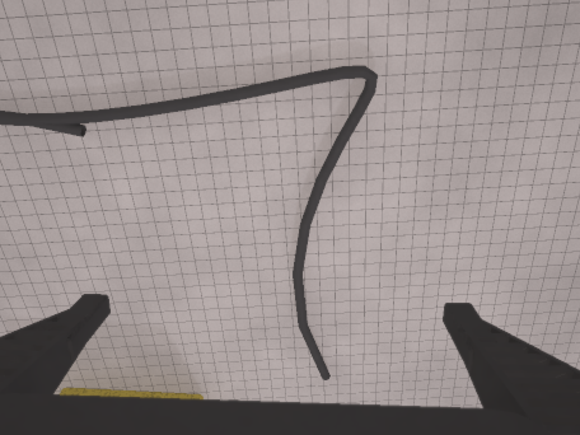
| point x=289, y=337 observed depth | 25.1 cm |
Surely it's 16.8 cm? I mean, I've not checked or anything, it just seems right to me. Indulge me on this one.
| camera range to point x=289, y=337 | 25.1 cm |
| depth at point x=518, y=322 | 24.6 cm |
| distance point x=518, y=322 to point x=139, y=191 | 22.1 cm |
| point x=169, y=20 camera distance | 16.8 cm |
